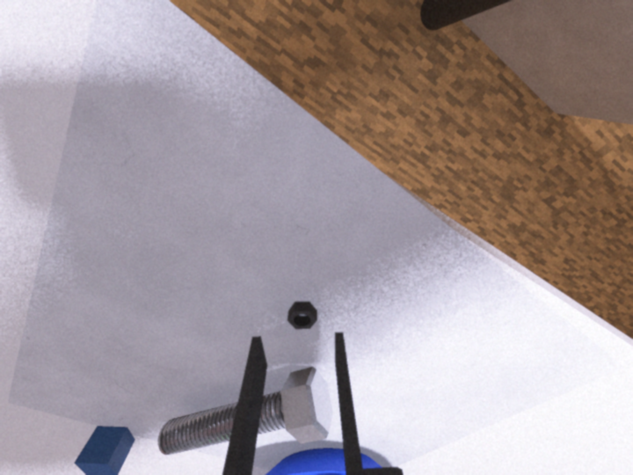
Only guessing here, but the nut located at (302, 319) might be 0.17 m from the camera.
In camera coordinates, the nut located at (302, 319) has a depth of 0.13 m.
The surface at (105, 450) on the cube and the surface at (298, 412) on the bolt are 0.16 m apart.
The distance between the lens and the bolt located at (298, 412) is 0.14 m.
